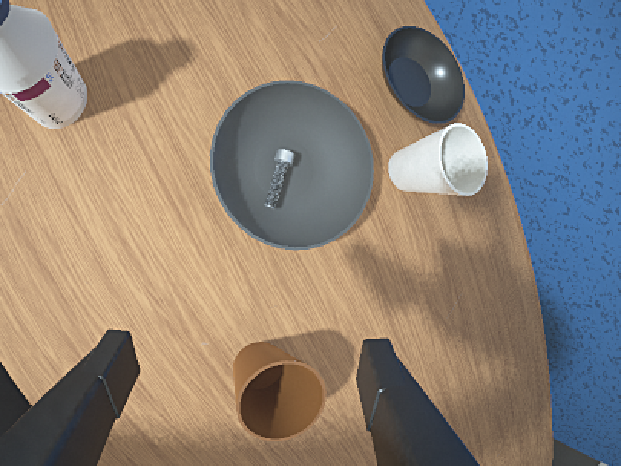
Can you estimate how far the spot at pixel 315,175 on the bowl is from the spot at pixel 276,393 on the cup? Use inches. 9.1
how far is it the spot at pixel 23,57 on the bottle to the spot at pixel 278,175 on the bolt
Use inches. 9.6
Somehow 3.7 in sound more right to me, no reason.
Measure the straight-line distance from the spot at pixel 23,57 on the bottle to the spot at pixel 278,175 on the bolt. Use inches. 9.6
